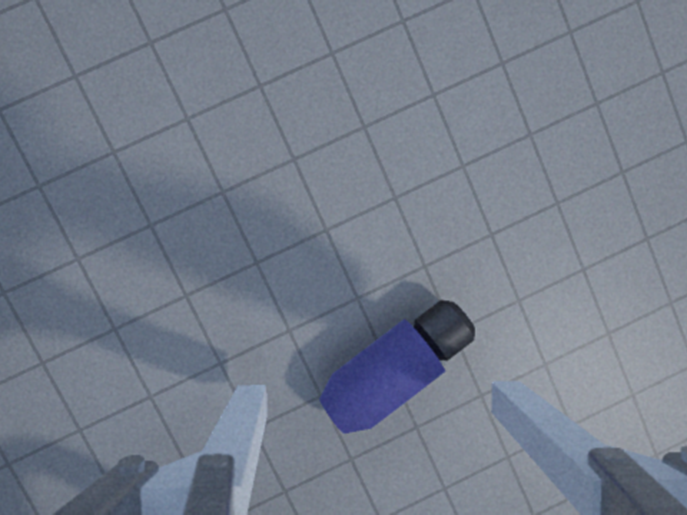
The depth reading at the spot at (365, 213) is 0.16 m.
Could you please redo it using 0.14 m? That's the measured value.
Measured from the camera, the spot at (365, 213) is 0.14 m away.
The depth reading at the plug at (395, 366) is 0.13 m.
